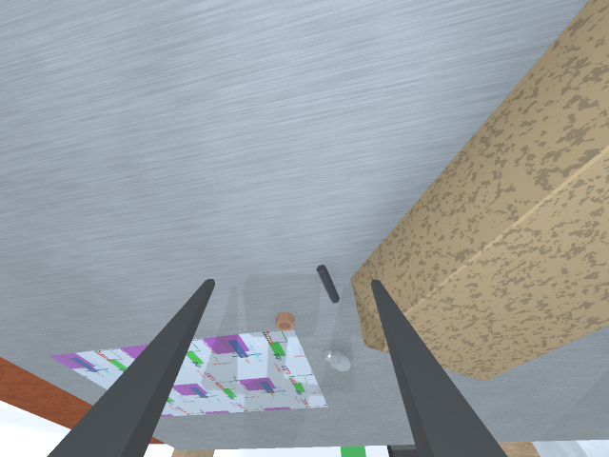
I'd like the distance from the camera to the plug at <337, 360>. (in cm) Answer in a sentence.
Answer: Relative to the camera, the plug at <337, 360> sits at a depth of 23.3 cm.
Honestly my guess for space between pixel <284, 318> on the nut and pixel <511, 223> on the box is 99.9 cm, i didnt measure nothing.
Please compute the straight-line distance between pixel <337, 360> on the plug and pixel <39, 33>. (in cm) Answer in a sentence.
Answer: The direct distance between pixel <337, 360> on the plug and pixel <39, 33> works out to 30.2 cm.
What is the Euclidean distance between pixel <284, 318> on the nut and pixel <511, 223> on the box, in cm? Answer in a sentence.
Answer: The segment joining pixel <284, 318> on the nut and pixel <511, 223> on the box has a length of 17.2 cm.
